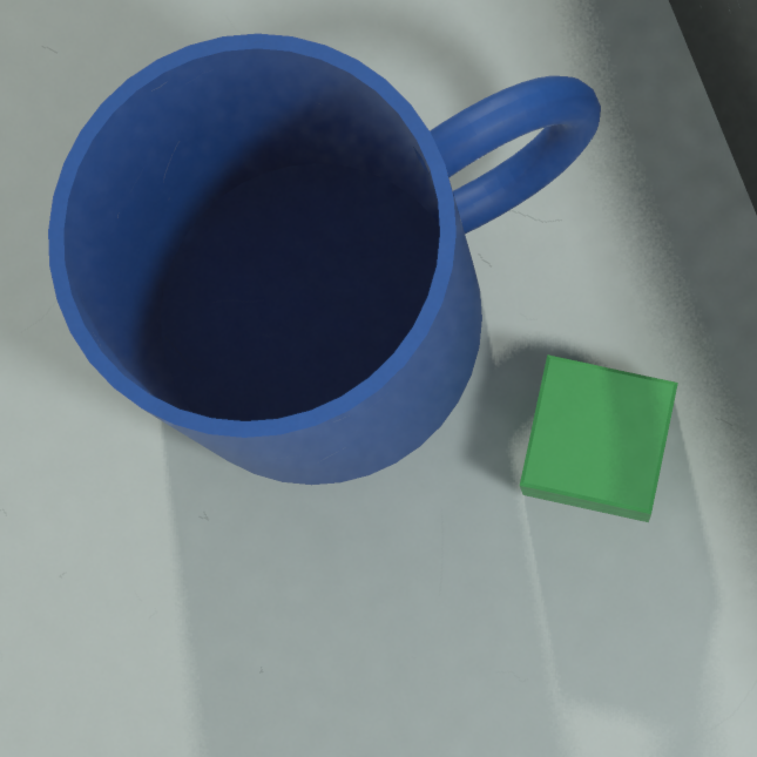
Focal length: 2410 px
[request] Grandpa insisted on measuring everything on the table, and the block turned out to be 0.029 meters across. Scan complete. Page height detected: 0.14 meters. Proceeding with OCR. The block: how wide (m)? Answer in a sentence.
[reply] The block has a width of 0.029 meters.
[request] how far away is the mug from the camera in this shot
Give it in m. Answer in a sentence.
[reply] The range from the camera to the mug is 0.567 meters.
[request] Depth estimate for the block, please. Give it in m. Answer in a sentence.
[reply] The depth at the block is 0.528 meters.
